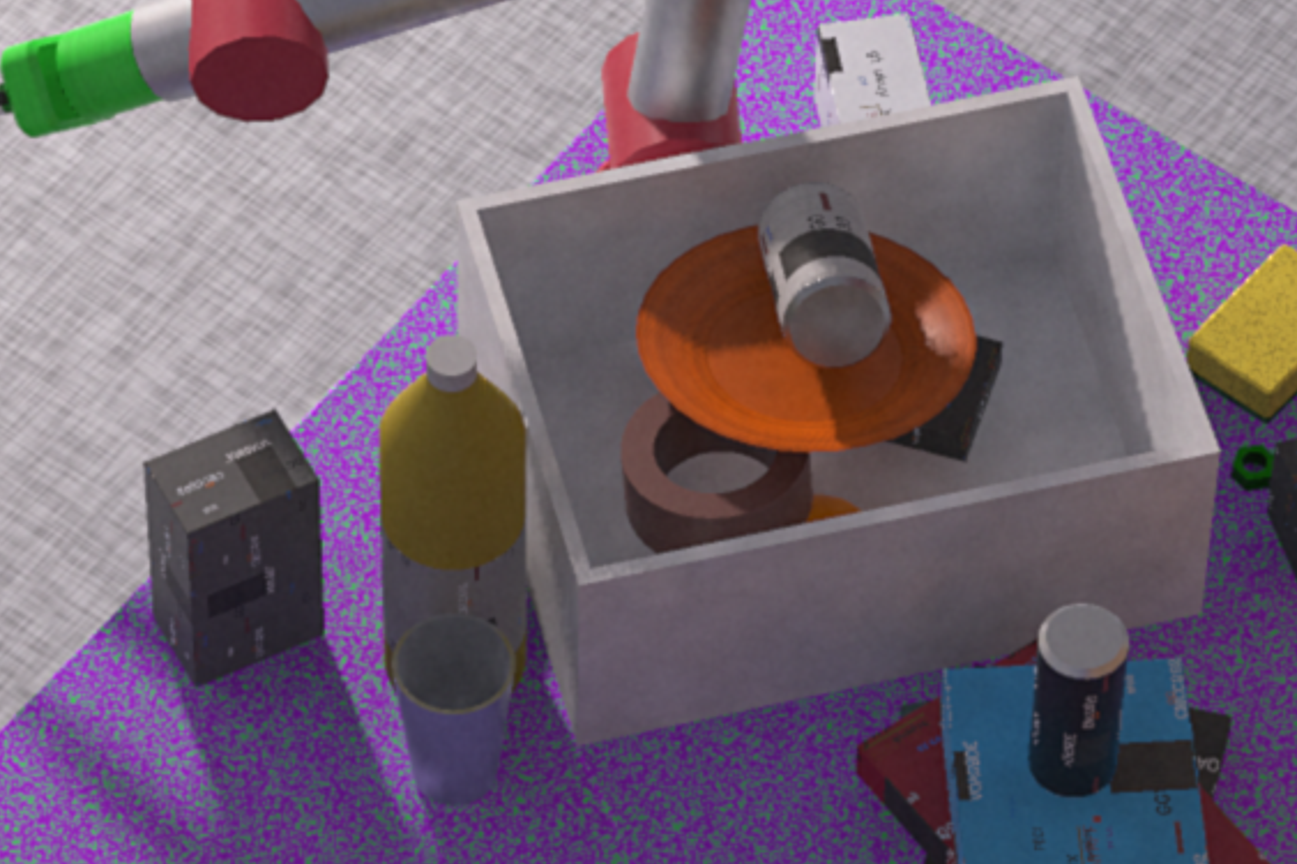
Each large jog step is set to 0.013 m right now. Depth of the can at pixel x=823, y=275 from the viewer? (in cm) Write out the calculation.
Real size ~ 6.5 cm
Edges: (771, 288), (874, 262)
Apparent size = sqrt((874 - 771)**2 + (288 - 262)**2) = 106 px
Focal length ~ 8270 px
Distance from the camera = focal length * real size / apparent size = 8270 * 6.5 / 106 = 507.1 cm
